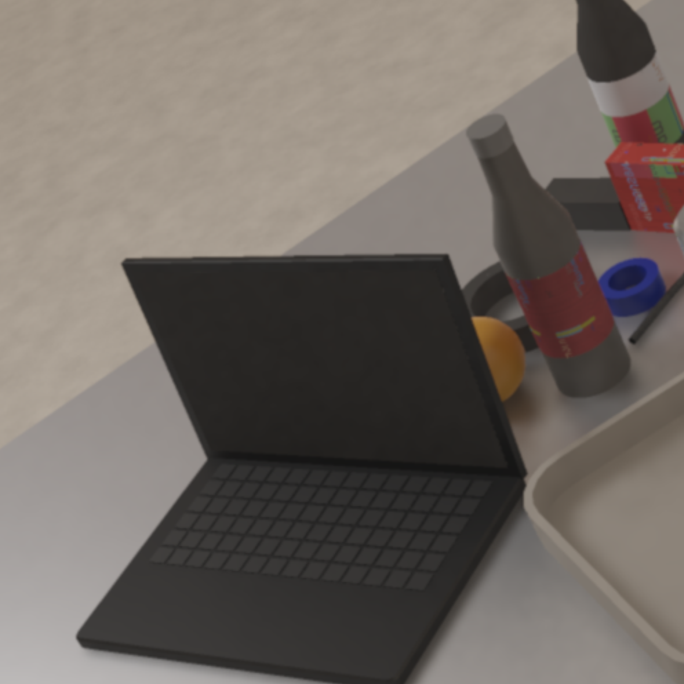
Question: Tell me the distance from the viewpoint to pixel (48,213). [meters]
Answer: 4 meters

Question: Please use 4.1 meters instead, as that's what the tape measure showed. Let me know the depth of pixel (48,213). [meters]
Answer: 4.1 meters

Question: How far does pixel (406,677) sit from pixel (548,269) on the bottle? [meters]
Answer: 0.3 meters

